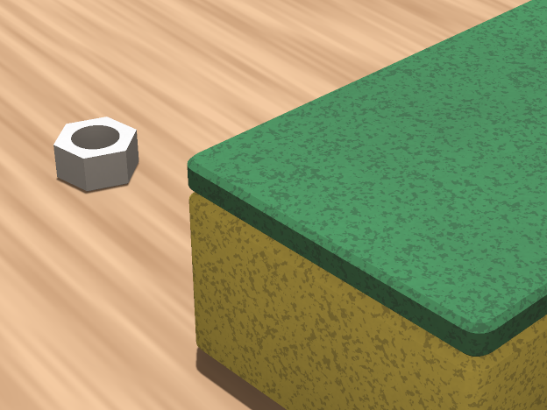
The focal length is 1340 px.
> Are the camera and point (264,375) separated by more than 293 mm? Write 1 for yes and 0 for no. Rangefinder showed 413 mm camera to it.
1
